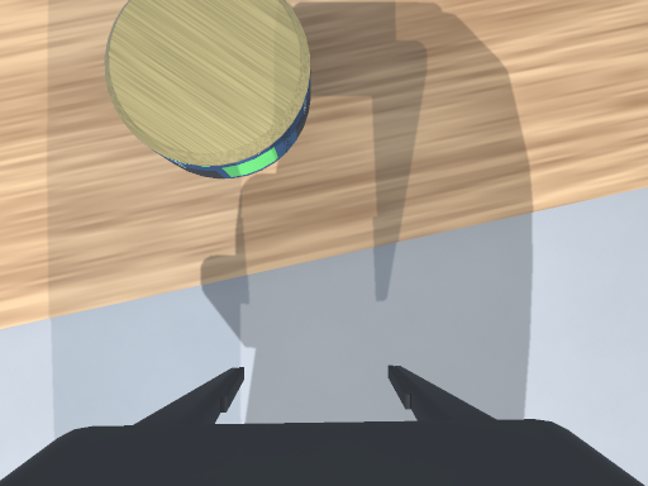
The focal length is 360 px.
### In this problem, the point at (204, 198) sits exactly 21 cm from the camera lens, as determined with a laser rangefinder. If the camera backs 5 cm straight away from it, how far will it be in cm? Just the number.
26

